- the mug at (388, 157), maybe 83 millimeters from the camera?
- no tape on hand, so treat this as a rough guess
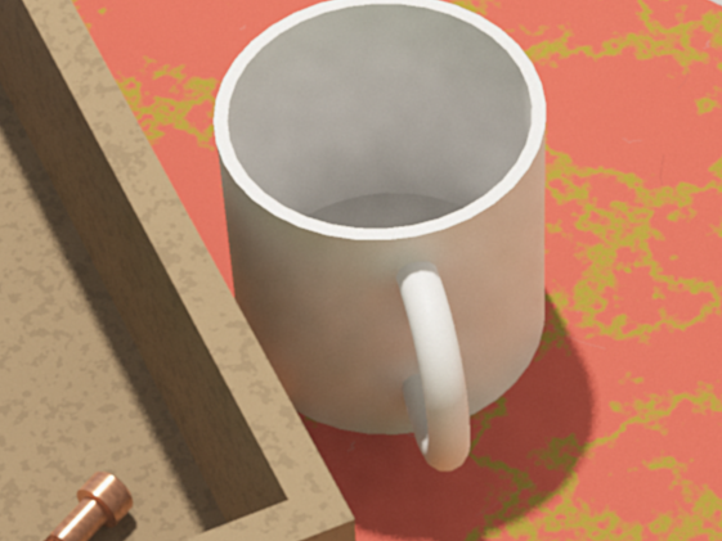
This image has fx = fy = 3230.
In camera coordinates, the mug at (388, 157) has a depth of 836 millimeters.
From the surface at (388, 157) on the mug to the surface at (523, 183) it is 85 millimeters.
